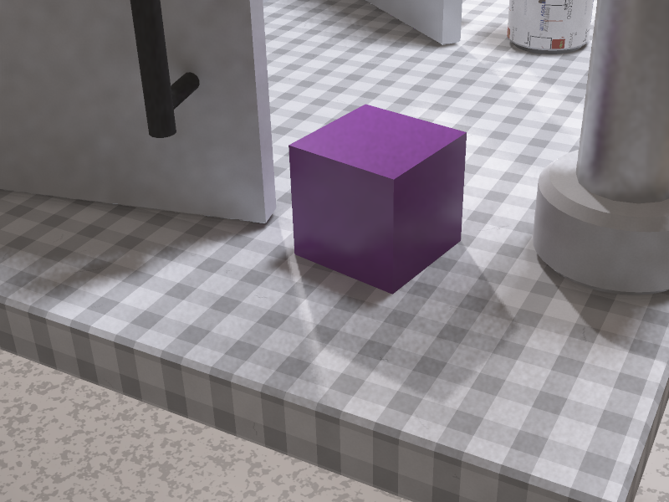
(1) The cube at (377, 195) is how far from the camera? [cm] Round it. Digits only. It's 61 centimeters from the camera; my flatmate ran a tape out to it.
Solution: 61
